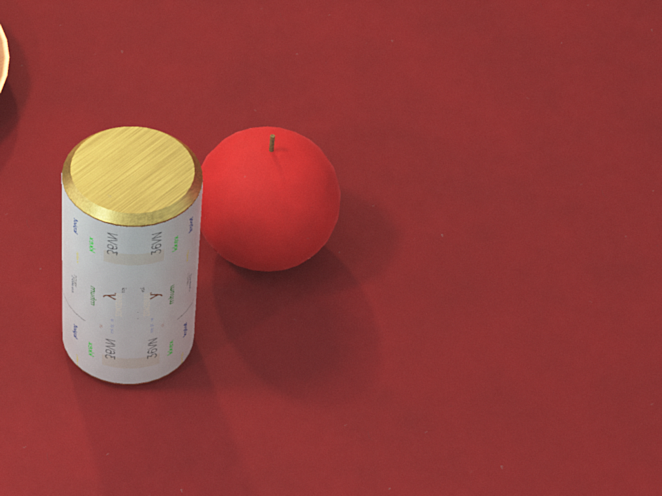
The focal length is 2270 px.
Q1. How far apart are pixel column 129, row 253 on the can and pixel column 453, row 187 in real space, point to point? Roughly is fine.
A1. ~0.25 metres.

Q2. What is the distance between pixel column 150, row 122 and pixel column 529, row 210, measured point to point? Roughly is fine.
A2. ~0.22 metres.

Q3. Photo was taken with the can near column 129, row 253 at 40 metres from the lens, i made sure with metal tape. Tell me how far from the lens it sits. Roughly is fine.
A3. It looks closer to 1.06 metres, so I'd double-check that 40 metres.

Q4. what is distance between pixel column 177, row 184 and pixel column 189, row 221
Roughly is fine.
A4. ~0.02 metres.

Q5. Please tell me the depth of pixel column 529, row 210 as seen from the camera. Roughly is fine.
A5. ~1.24 metres.

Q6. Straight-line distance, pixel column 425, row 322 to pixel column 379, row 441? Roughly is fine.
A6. ~0.08 metres.

